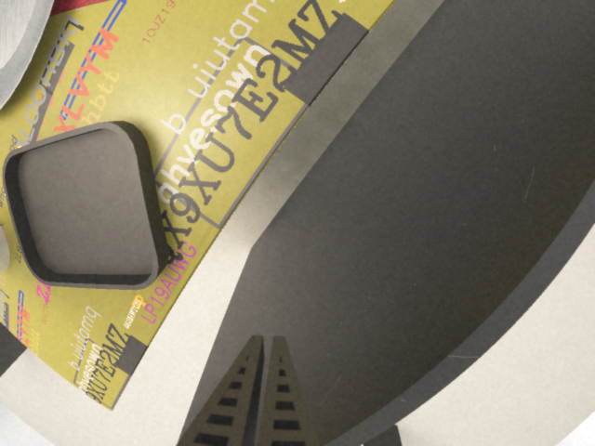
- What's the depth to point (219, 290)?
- approx. 127cm
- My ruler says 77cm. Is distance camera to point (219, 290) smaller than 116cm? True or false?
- true
